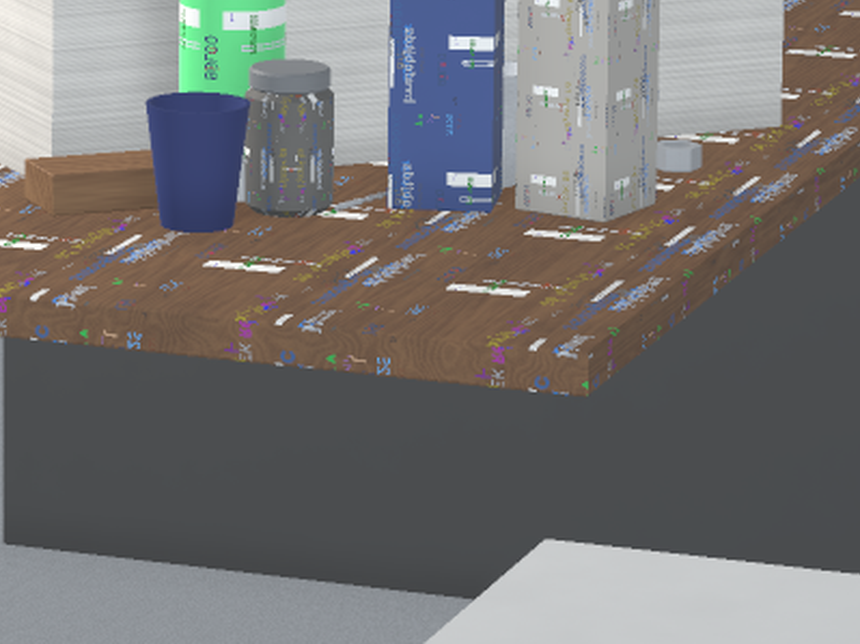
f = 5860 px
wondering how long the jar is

around 0.11 m

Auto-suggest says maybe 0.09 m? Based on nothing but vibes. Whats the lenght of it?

around 0.11 m

